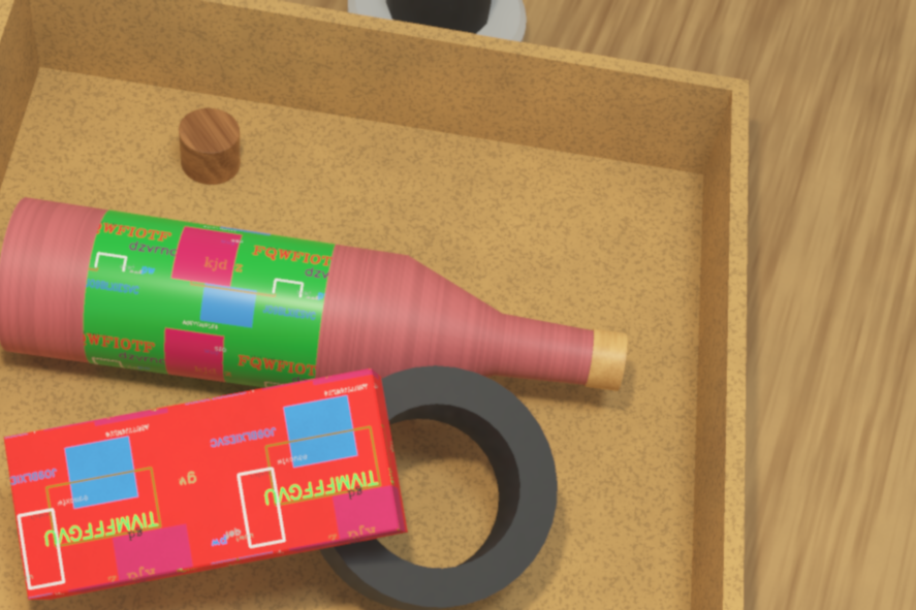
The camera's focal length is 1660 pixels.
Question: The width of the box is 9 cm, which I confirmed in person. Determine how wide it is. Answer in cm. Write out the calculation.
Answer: True span = 9.0 cm (as stated)
No estimate is needed, so the answer is 9.0 cm.
